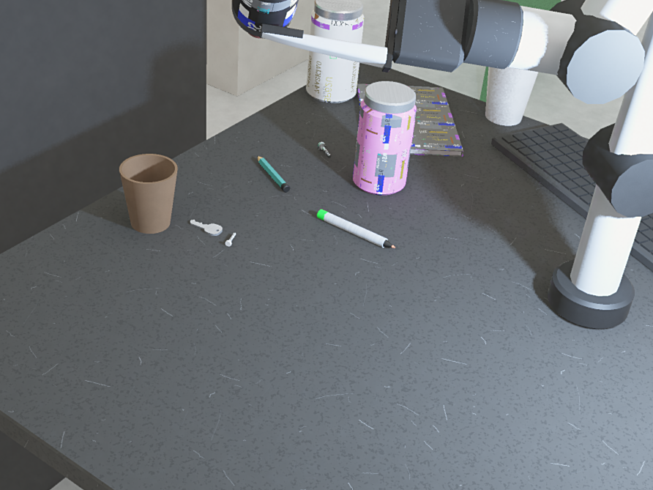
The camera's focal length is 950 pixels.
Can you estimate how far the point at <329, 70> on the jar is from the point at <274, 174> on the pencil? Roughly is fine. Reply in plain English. roughly 25cm
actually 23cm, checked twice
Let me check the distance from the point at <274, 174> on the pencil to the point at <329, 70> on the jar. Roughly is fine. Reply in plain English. According to the information above, 23cm.
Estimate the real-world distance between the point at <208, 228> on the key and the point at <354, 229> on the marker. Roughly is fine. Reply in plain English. 17cm
